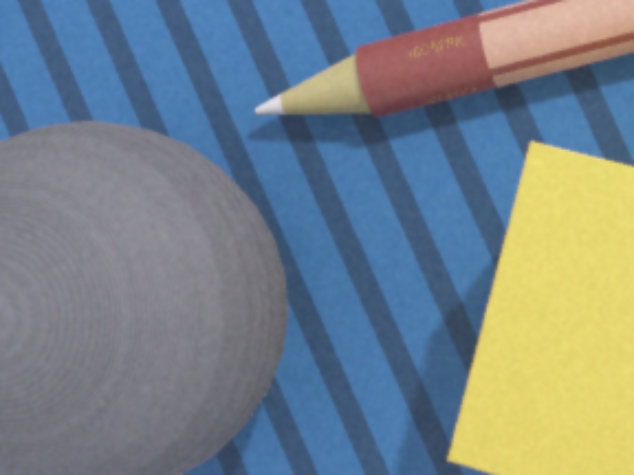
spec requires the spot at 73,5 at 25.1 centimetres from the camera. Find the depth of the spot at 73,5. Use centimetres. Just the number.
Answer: 22.2
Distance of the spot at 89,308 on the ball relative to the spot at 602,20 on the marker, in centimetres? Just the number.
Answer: 8.6
